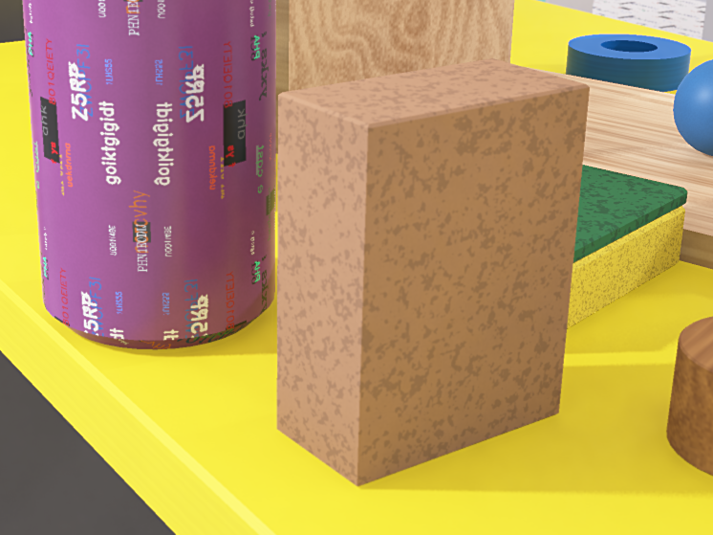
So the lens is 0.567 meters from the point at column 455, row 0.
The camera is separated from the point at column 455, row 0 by 0.567 meters.
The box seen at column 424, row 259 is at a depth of 0.273 meters.
